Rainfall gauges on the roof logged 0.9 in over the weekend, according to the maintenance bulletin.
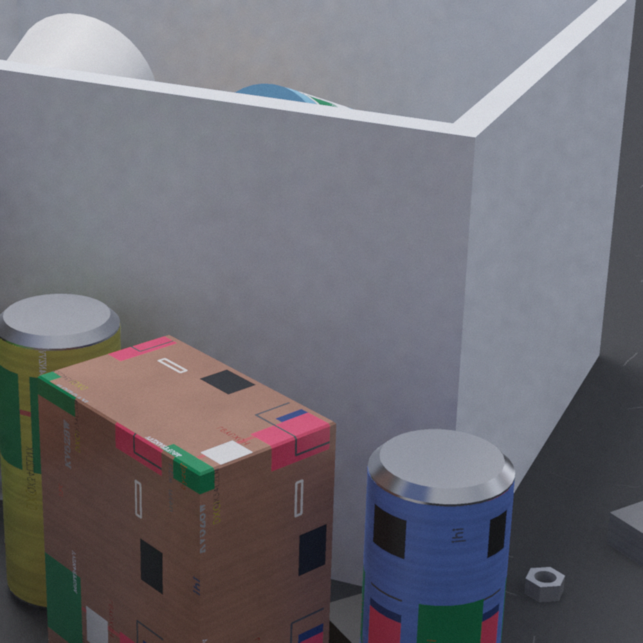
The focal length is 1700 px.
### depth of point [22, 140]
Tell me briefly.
Close to 30 in.

